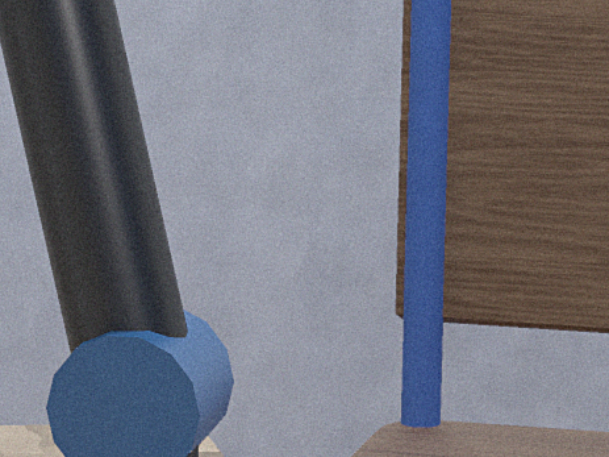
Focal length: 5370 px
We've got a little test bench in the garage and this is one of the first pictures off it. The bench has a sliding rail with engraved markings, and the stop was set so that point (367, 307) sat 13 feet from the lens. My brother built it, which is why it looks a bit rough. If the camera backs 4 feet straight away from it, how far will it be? 17 feet
